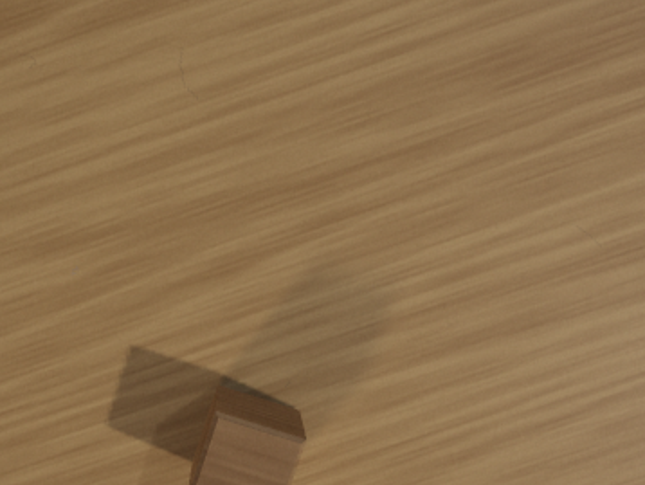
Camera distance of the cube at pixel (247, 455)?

23.6cm, roughly.

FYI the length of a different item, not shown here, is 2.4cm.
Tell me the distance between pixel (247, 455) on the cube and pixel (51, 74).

It's about 13.7cm.

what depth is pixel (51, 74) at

Estimated at 24.4cm.

